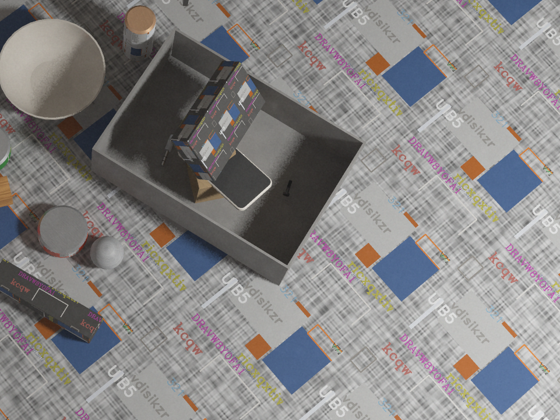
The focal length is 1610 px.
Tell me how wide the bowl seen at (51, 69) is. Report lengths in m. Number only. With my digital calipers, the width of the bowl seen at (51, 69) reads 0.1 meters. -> 0.1
